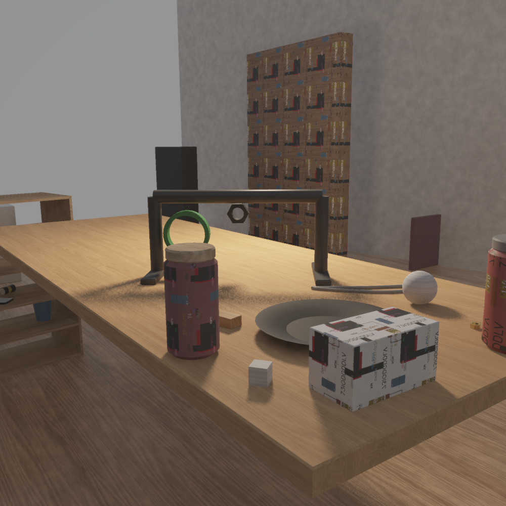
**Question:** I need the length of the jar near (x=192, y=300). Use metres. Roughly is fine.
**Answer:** 0.15 metres

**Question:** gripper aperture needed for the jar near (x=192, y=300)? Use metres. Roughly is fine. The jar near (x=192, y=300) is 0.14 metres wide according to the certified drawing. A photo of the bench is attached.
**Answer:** 0.14 metres

